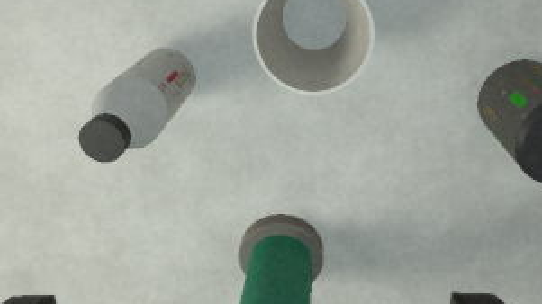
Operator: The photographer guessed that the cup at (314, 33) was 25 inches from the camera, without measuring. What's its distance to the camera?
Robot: 18 inches
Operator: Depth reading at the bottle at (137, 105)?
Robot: 14.5 inches
